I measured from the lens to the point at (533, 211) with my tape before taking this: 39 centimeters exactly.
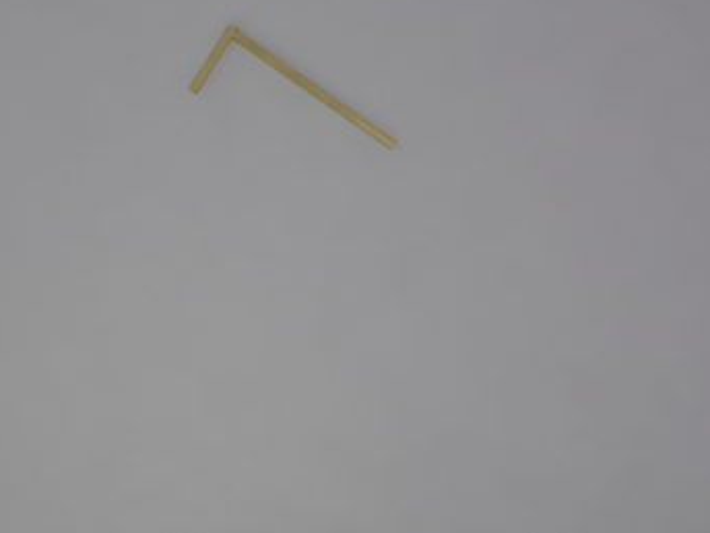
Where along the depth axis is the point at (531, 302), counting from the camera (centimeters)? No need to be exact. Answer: 40 centimeters.
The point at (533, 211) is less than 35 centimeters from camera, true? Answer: No.
